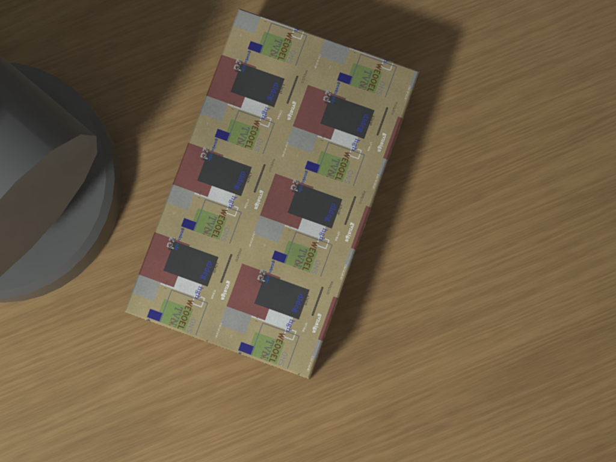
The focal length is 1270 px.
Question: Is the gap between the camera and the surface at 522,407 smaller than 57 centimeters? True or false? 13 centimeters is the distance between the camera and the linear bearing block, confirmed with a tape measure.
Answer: False

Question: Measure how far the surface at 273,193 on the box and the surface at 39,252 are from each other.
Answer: ~13.2 centimeters

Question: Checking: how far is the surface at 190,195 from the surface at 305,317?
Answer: ~8.7 centimeters

